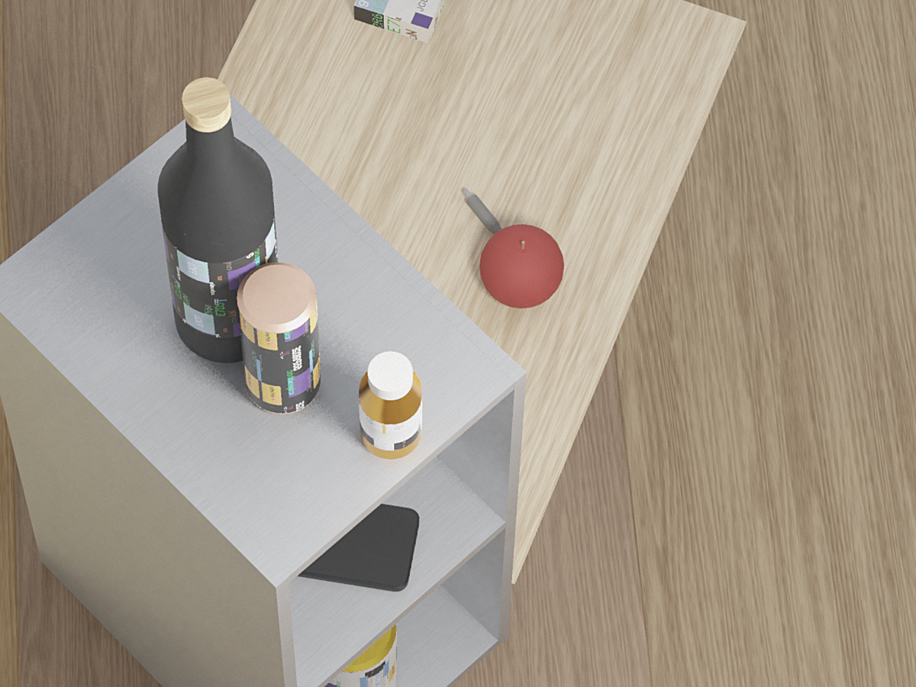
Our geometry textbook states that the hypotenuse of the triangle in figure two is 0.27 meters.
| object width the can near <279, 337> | 0.05 meters. |
